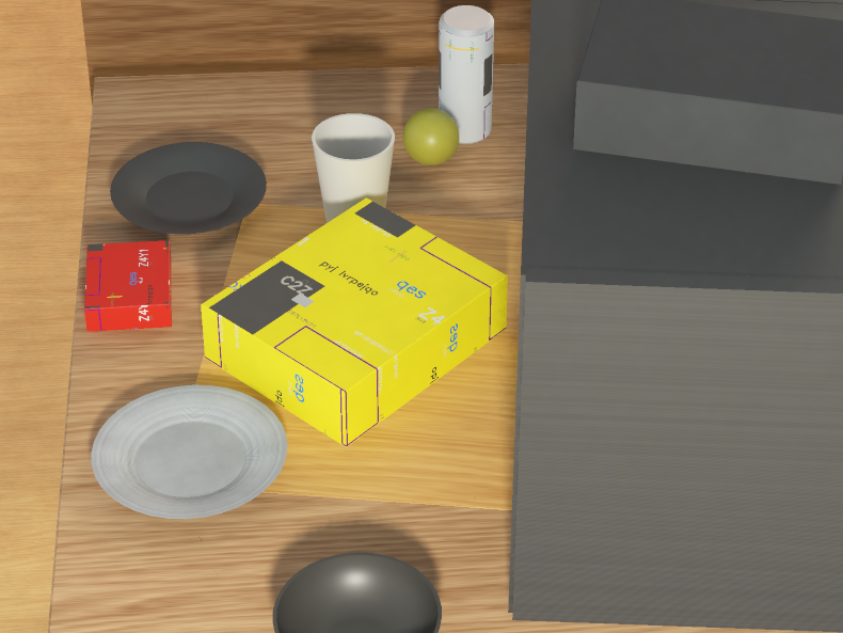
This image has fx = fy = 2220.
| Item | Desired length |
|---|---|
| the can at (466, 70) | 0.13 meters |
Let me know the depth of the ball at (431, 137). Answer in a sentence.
I'd estimate 2.14 meters.
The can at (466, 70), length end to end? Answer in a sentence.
It comes to about 0.14 meters.
